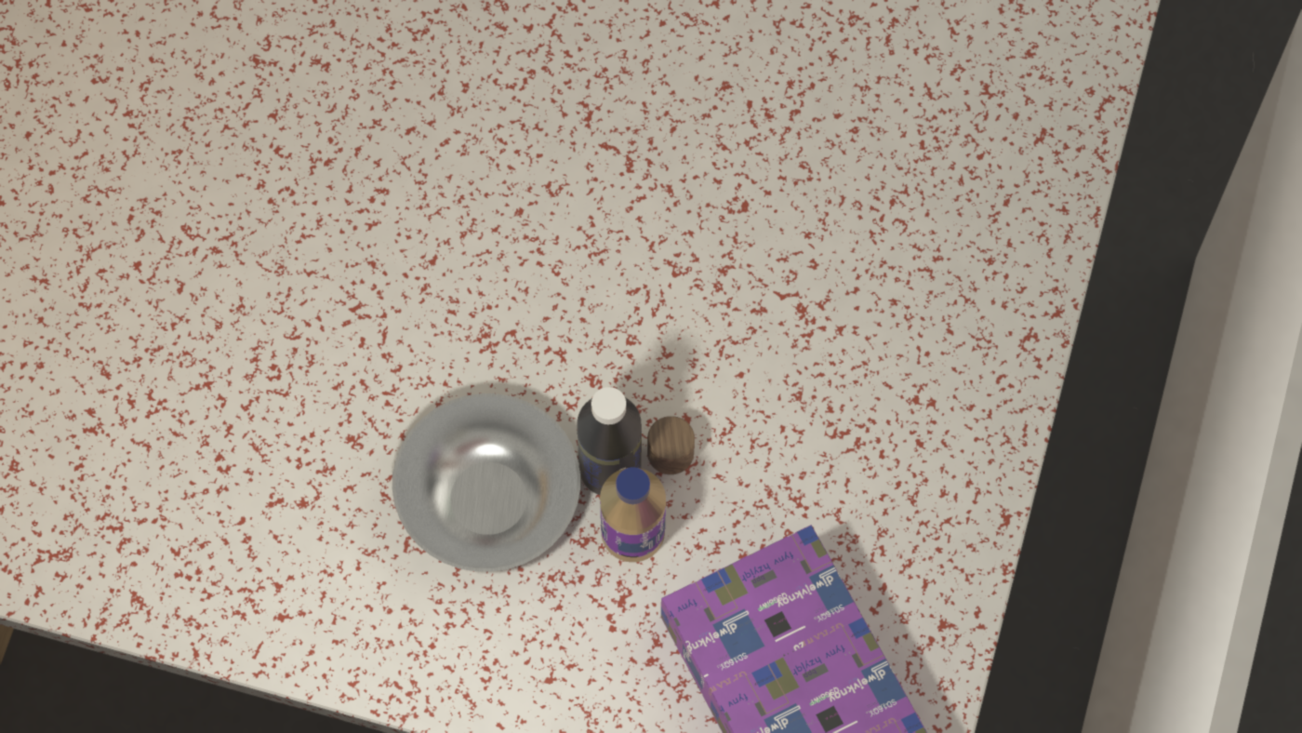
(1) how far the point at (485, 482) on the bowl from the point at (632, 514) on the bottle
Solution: about 0.6 ft
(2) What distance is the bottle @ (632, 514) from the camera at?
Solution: about 9.2 ft
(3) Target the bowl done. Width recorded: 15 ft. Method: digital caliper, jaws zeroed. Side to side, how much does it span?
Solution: 15 ft can't be right. It looks like about 0.6 ft.
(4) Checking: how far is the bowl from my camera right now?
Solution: about 9.7 ft
